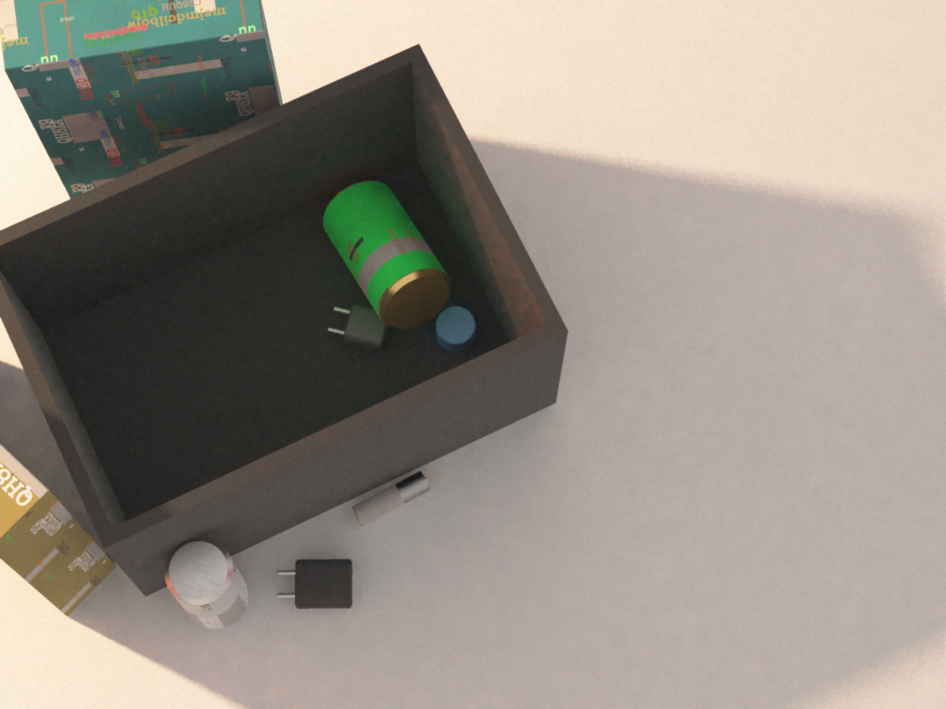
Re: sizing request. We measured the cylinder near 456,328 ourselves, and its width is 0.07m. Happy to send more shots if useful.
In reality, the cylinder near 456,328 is 0.07m wide.
